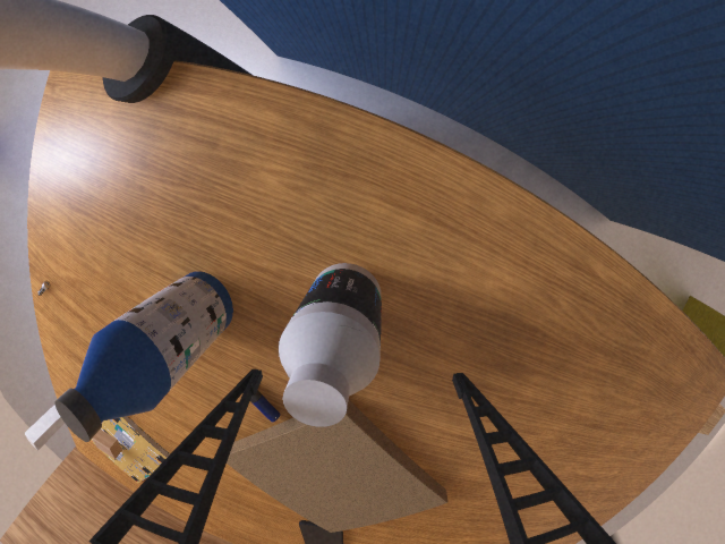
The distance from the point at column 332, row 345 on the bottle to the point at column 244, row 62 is 109.2 cm.
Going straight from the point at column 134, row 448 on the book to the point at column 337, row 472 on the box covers 37.8 cm.
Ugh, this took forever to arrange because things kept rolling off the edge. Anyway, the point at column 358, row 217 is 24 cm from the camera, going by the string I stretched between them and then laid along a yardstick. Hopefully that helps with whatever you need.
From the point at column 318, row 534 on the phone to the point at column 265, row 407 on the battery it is 34.8 cm.
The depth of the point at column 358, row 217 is 24 cm.
